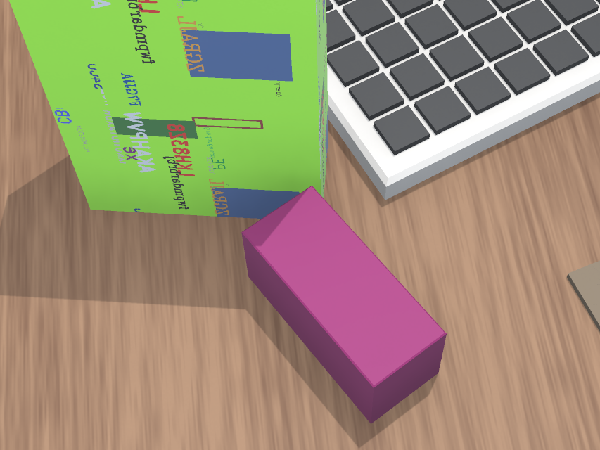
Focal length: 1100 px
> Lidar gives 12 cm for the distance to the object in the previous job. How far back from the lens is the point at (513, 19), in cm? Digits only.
45.3
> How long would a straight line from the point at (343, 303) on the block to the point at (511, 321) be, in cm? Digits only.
7.2
